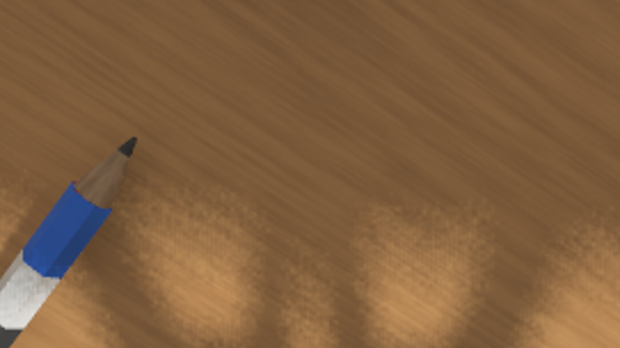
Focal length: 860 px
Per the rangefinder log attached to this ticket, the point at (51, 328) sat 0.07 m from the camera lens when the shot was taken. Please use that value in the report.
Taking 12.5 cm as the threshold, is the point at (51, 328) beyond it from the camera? Nope
